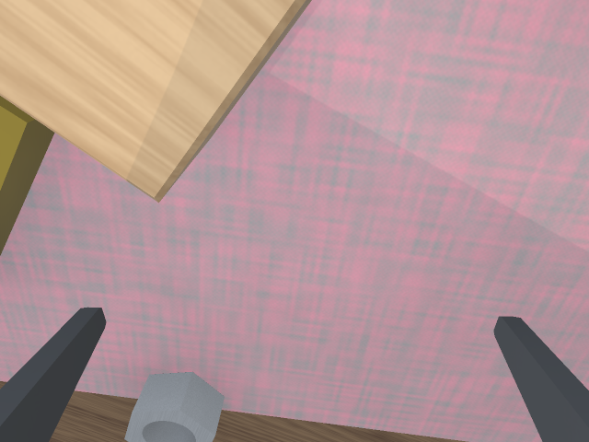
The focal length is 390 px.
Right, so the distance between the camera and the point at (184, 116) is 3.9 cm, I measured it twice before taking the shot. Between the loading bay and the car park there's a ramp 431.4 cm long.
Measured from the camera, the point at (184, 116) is 3.9 cm away.
